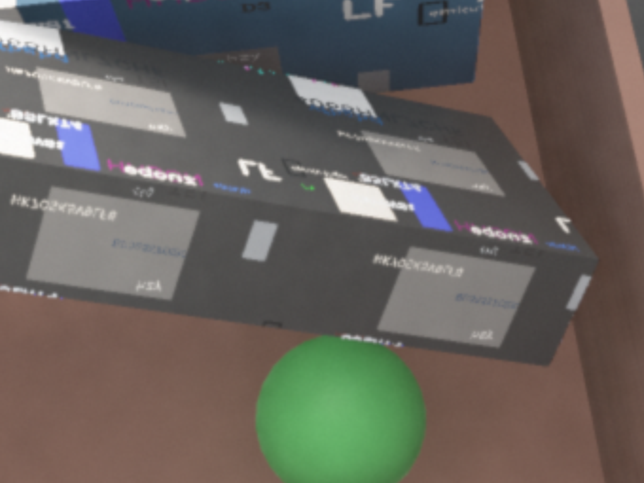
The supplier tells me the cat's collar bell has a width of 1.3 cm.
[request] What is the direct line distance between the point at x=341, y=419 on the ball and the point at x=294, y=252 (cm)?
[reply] 8.9 cm
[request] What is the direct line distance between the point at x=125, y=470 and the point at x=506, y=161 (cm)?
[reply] 16.7 cm
